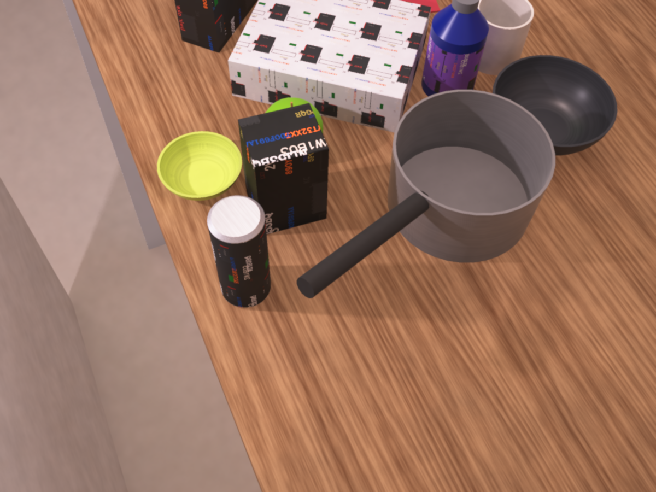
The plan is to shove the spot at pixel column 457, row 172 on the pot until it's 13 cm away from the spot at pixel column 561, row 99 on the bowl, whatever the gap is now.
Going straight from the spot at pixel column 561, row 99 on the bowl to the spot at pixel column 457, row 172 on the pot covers 18 cm.
